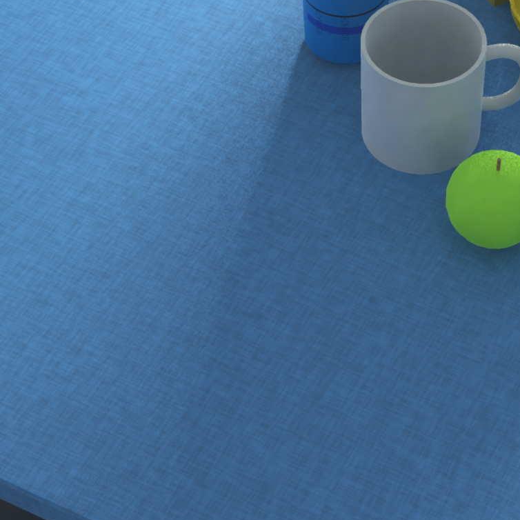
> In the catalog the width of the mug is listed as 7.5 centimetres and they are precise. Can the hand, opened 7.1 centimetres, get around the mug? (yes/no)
no
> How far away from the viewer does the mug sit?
around 77.4 centimetres
